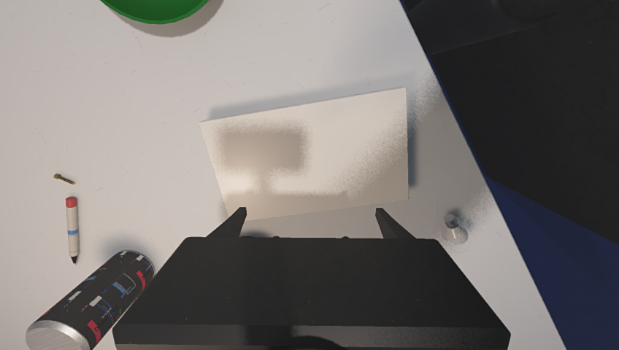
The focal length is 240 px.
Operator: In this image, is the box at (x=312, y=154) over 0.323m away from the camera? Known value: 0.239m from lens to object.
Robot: No
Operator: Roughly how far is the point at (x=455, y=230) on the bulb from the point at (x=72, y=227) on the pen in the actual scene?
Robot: 0.455m
